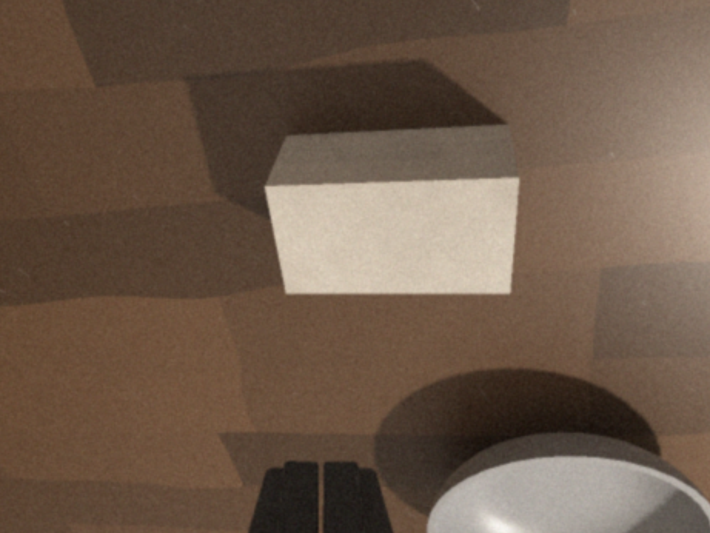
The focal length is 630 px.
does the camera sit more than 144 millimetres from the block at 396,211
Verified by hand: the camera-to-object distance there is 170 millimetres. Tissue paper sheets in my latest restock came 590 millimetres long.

yes

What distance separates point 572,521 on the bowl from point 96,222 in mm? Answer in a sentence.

It comes to 242 millimetres.

